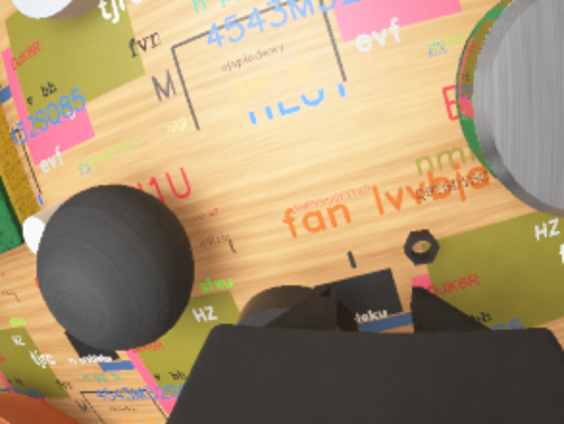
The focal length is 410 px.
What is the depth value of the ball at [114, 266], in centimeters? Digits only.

13

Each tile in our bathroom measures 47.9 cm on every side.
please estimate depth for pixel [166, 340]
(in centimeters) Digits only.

21.4

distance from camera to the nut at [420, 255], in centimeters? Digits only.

16.7

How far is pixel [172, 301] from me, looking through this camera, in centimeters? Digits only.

14.6

